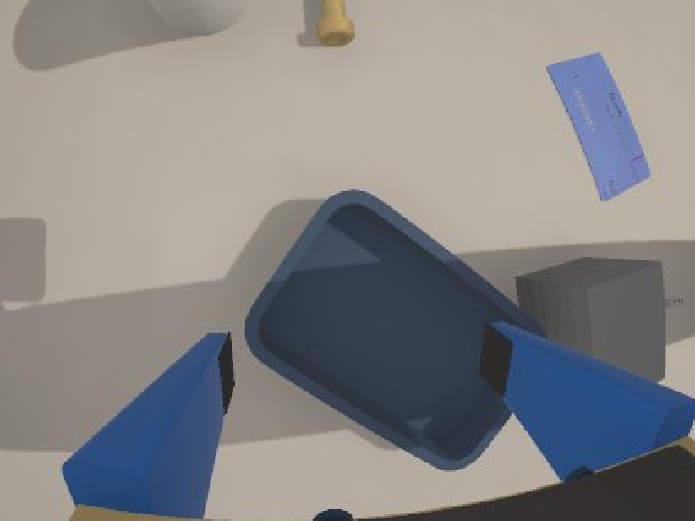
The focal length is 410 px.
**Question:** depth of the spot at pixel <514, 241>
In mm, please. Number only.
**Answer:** 202

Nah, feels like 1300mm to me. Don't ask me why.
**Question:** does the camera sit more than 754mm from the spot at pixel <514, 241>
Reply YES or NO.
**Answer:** NO

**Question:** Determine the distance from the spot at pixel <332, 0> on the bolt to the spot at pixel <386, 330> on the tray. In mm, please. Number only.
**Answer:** 164

